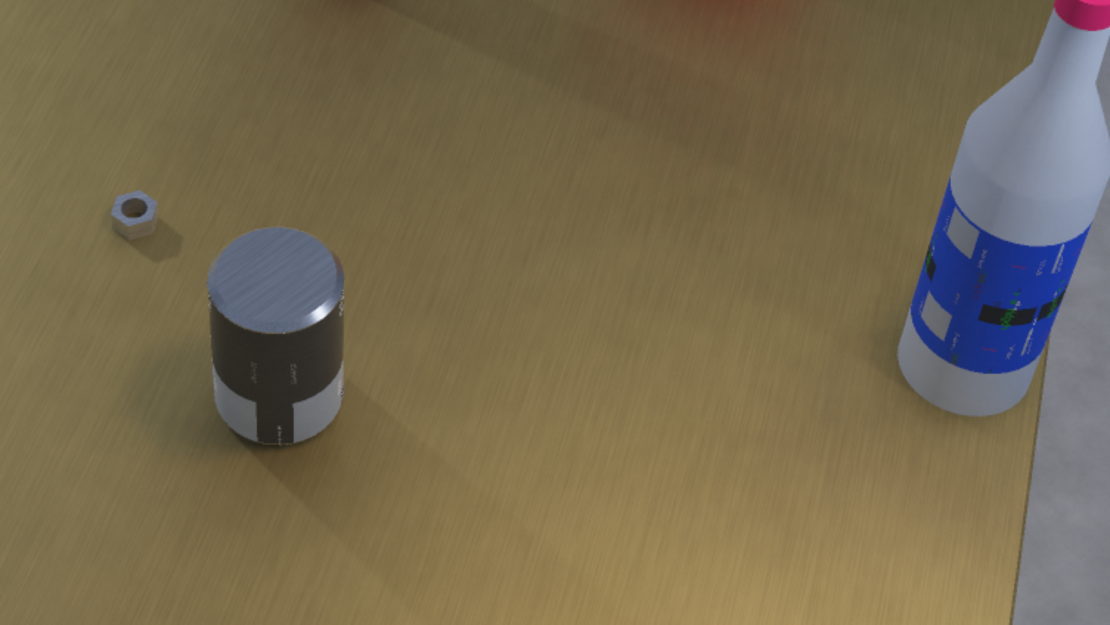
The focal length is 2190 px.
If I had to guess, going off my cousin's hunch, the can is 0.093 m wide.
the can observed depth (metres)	1.162
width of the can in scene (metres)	0.071
